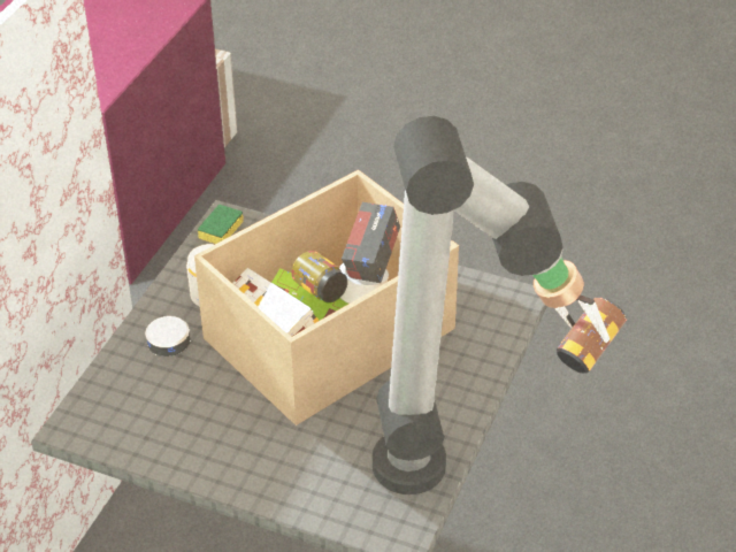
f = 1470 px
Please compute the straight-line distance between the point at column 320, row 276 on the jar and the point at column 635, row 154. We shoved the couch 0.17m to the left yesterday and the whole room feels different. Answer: about 2.31m
